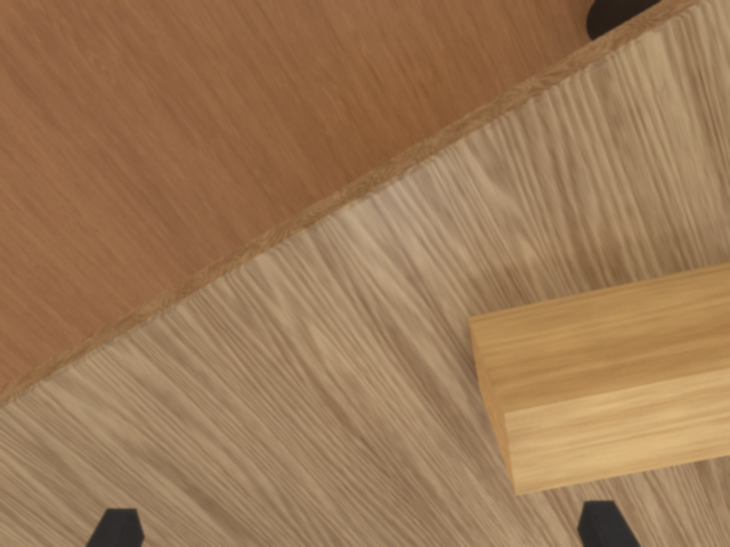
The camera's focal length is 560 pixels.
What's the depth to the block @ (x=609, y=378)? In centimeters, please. around 22.1 centimeters
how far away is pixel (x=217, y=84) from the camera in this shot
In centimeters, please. around 96.6 centimeters
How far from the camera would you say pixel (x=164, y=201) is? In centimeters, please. around 106.1 centimeters
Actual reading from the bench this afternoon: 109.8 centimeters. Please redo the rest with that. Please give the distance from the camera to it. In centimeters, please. 109.8 centimeters
